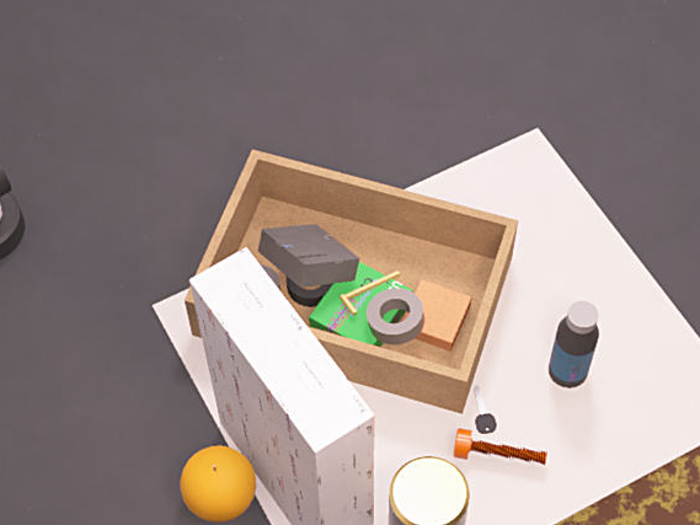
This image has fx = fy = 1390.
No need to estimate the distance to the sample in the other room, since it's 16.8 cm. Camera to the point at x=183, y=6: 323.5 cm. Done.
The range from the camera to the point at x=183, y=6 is 323.5 cm.
